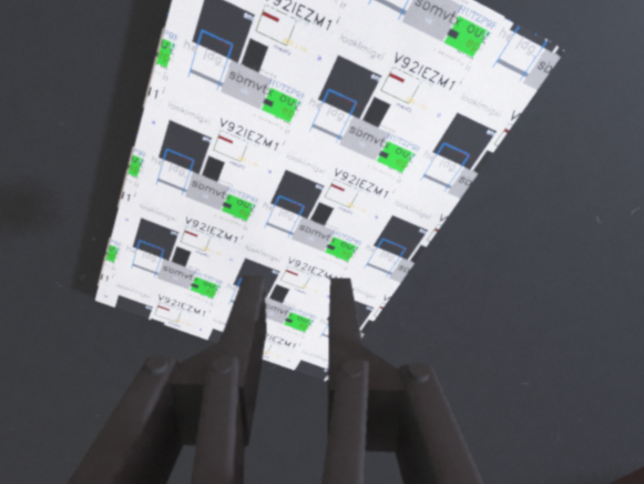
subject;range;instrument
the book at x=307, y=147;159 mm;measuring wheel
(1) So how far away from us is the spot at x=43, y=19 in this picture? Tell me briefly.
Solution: Depth: 150 mm.
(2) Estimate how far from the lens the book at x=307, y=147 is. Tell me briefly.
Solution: That's 159 mm.
